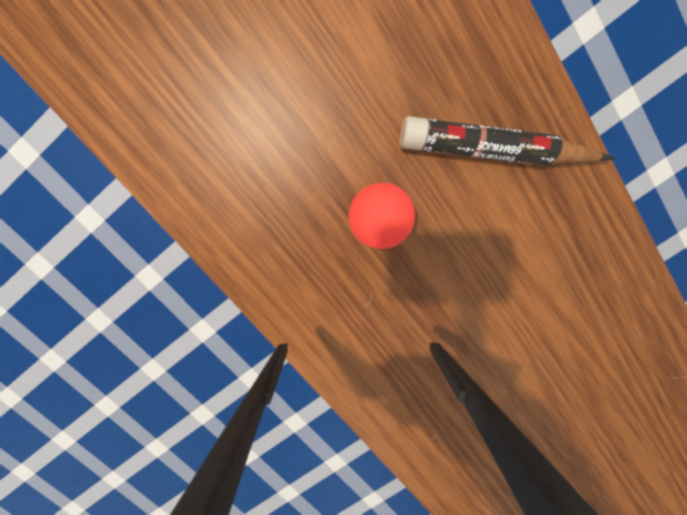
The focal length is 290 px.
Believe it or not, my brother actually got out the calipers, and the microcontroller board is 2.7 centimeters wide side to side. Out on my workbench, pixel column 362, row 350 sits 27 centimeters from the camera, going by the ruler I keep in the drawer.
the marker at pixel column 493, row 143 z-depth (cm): 21
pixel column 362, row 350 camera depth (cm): 27
